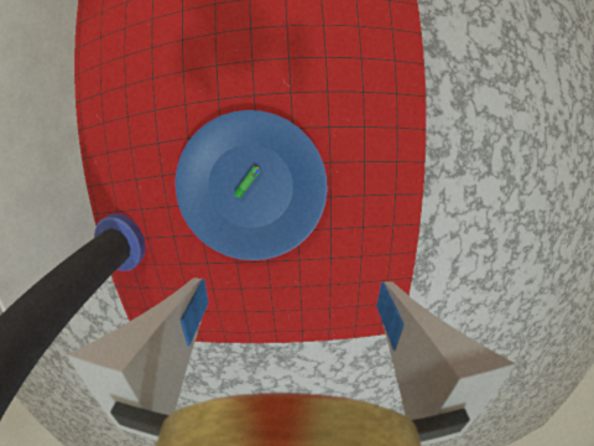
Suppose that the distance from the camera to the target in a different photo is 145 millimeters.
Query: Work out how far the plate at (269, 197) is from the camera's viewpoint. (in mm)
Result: 348
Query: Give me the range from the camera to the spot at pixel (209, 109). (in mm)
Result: 311
